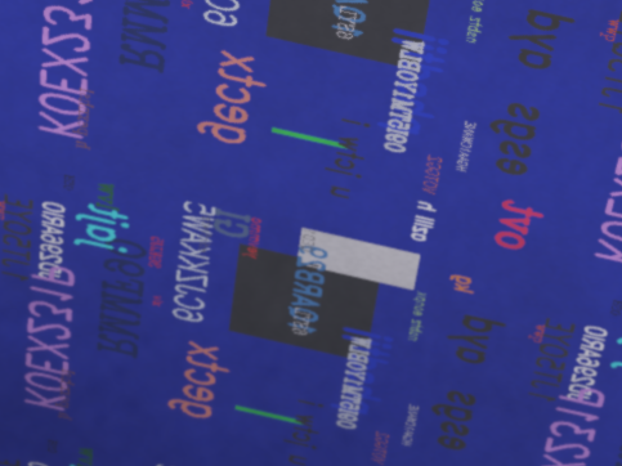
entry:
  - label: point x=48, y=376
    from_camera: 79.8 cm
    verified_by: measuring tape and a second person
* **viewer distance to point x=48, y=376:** 79.8 cm.
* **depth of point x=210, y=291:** 76.3 cm.
